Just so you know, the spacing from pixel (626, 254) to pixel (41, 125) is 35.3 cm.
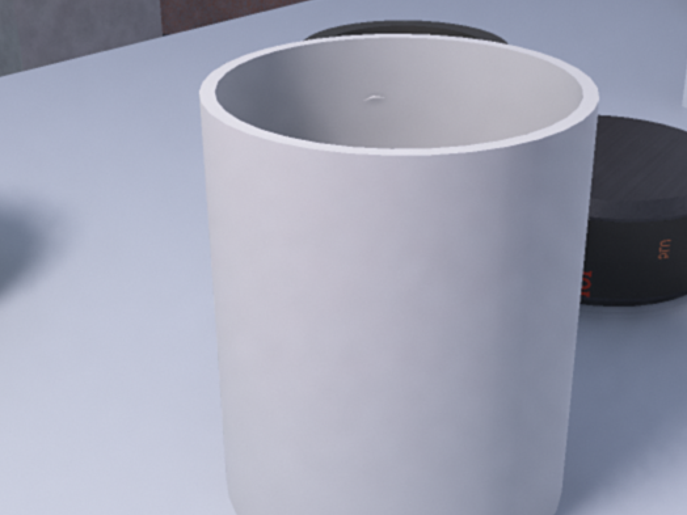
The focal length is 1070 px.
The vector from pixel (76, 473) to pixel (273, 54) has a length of 13.7 cm.
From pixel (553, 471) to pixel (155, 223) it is 24.9 cm.
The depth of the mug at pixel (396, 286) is 24 cm.
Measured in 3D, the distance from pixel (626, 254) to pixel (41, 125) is 35.3 cm.
